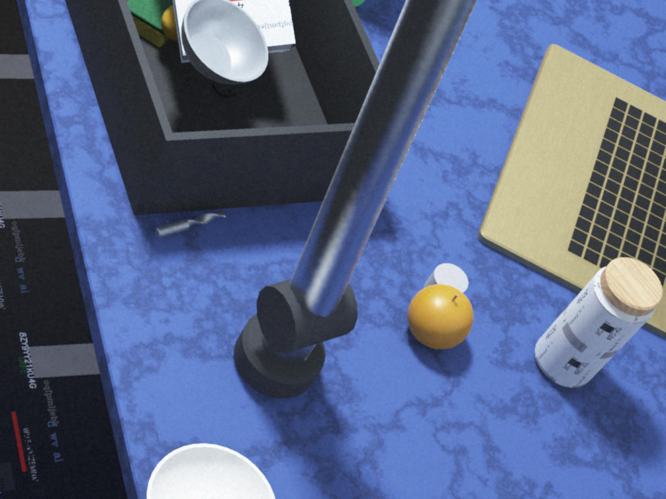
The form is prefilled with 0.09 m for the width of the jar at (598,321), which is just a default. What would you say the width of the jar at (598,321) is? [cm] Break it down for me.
Distance from the camera ≈ 149.5 cm
Edges: (574, 299), (622, 345)
Size in the image = √((622 − 574)² + (345 − 299)²) = 66 px
Focal length ≈ 1550 px
True size = distance from the camera × size in the image / focal length = 149.5 × 66 / 1550 = 6.4 cm
